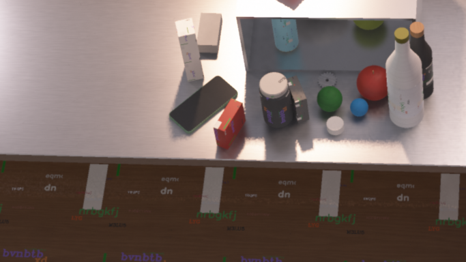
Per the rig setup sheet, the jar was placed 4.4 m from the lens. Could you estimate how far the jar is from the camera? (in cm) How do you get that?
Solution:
Depth ≈ 440.0 cm (your figure)
Answer: 440.0 cm
